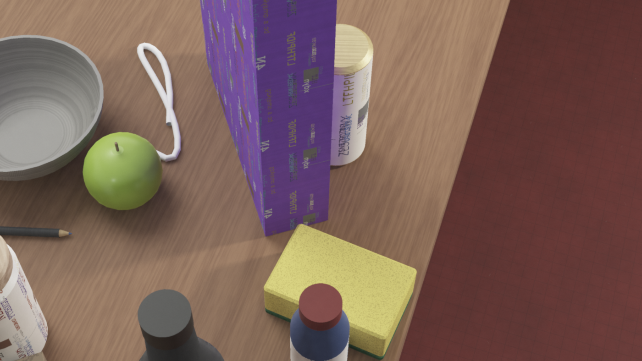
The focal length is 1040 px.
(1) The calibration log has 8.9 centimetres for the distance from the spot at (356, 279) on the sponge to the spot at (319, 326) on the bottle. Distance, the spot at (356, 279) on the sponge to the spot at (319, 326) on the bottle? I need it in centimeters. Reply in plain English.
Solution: The answer is 8.9 centimetres.
